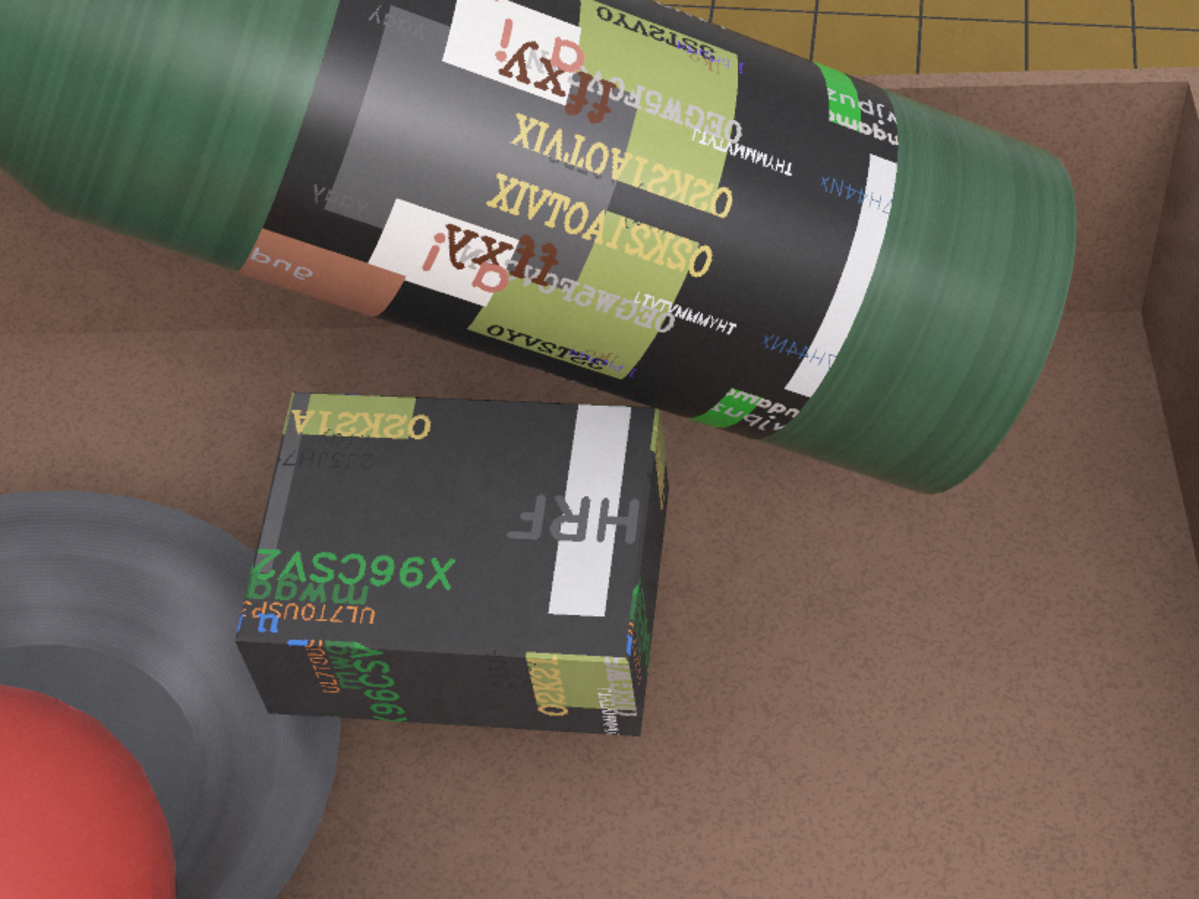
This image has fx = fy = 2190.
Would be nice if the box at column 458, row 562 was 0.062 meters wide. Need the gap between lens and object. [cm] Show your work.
Real size: about 8.2 cm
Edges: (256, 547), (658, 572)
Size in pixels = sqrt((658 - 256)^2 + (572 - 547)^2) = 403 px
Depth = focal length * real size / size in pixels = 2190 * 8.2 / 403 = 44.6 cm
